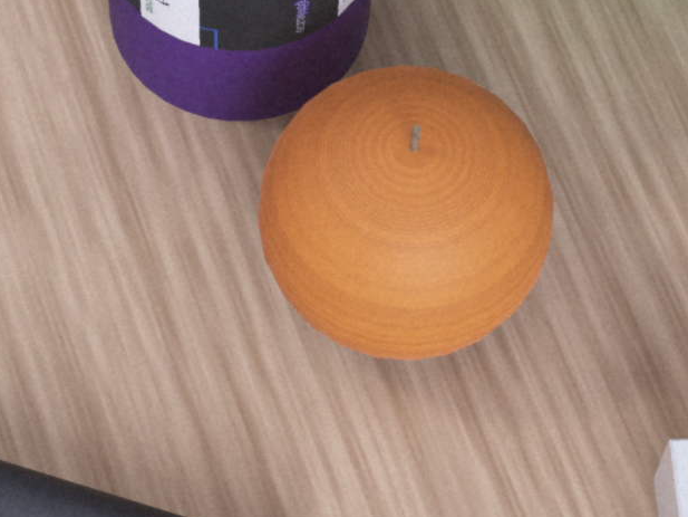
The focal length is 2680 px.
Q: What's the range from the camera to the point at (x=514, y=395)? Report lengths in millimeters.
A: 734mm.
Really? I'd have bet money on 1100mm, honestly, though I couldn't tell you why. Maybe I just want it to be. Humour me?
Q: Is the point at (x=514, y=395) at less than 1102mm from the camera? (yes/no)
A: yes
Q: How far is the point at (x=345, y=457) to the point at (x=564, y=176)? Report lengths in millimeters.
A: It's about 106mm.
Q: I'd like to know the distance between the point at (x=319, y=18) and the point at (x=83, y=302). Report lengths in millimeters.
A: I'd say 102mm.
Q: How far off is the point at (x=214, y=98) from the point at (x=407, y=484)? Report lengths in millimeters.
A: ~124mm
